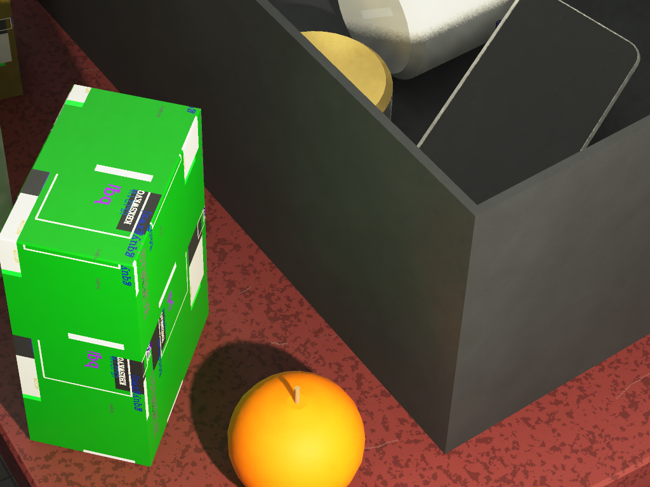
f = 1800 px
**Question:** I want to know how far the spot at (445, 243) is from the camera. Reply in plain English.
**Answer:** Close to 77 centimetres.

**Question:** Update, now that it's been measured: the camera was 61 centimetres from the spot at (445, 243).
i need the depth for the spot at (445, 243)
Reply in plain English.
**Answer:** 61 centimetres from the camera.

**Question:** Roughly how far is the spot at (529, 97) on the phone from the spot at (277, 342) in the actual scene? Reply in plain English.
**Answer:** It comes to 16 centimetres.

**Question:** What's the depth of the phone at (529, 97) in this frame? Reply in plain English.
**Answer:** 77 centimetres.

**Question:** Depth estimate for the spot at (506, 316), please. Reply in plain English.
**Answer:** The camera is 64 centimetres from the spot at (506, 316).

